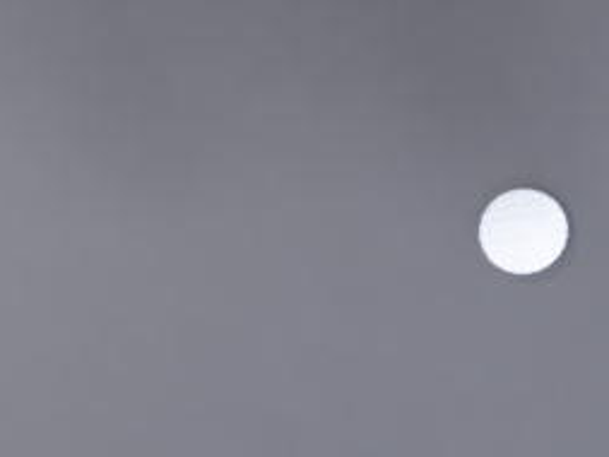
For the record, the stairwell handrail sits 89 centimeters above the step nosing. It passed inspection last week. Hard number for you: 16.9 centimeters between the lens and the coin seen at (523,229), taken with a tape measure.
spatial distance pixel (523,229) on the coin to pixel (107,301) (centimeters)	10.5
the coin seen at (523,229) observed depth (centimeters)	16.9
